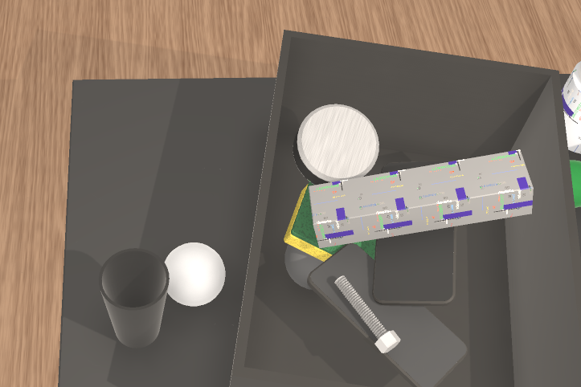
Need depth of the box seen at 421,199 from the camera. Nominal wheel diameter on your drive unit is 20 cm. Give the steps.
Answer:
Actual size ~ 6.0 cm
Edges: (416, 168), (427, 230)
Size in pixels = sqrt((427 - 416)**2 + (230 - 168)**2) = 63 px
Focal length ~ 850 px
Distance from the camera = focal length * actual size / size in pixels = 850 * 6.0 / 63 = 81.0 cm
